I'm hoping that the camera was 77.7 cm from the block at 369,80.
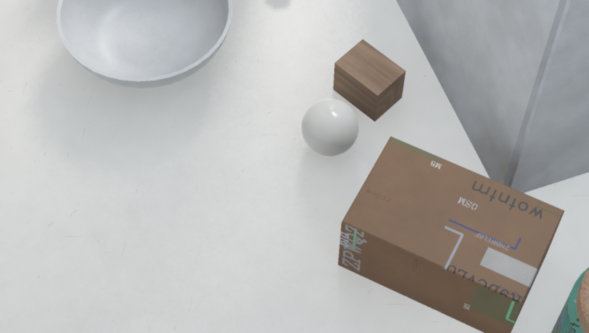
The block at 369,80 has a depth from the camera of 86.5 cm.
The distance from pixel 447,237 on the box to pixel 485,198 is 4 cm.
